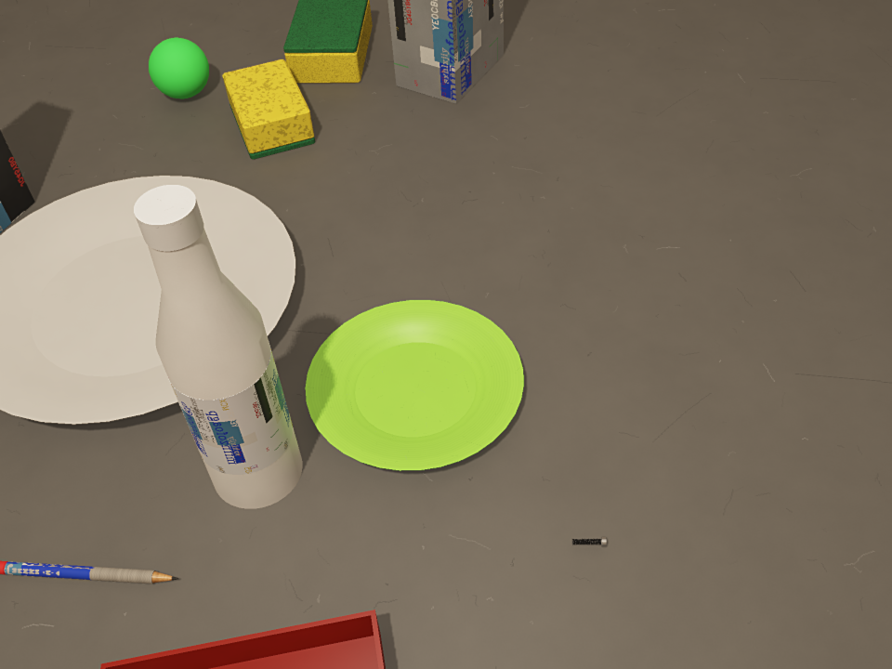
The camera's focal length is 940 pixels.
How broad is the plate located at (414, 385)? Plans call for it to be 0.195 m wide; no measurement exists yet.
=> 0.152 m
